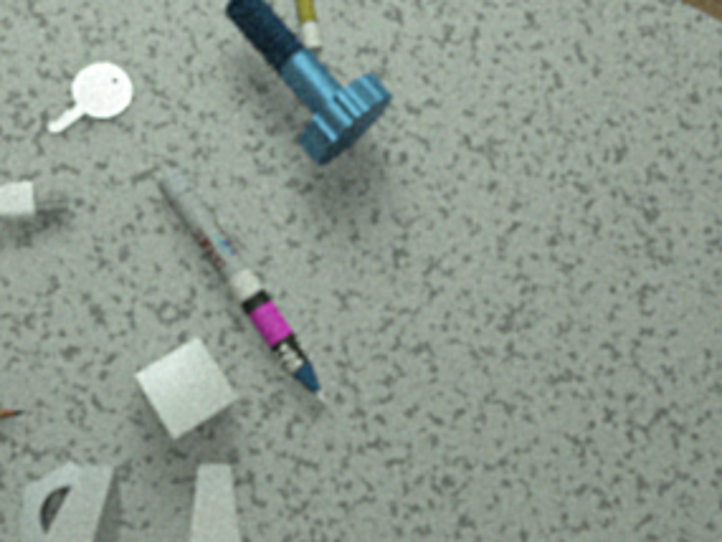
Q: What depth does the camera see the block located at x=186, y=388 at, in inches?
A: 11.9 inches
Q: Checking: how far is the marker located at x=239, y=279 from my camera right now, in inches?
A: 13.4 inches
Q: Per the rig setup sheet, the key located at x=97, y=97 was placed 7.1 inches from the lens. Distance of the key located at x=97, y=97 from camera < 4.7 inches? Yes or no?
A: No
